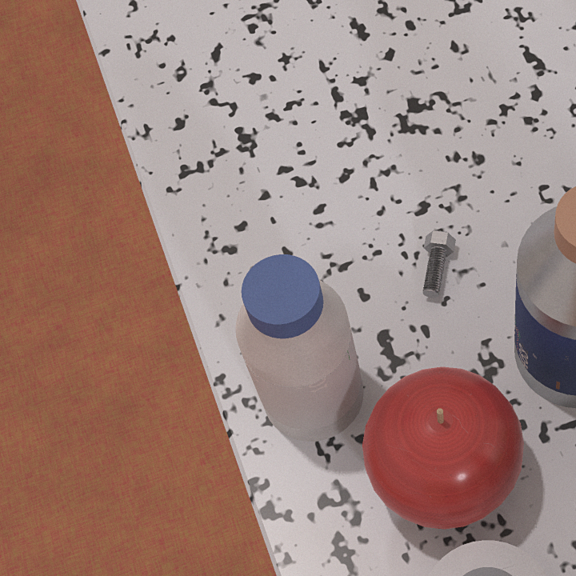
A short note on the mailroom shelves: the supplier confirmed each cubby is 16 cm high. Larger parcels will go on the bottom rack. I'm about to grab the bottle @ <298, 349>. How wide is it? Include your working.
Depth ~ 54.6 cm
Edge pixels: (246, 364), (350, 330)
Apparent span = sqrt((350 - 246)**2 + (364 - 330)**2) = 109 px
Focal length ~ 1370 px
Real span = depth * apparent span / focal length = 54.6 * 109 / 1370 = 4.3 cm
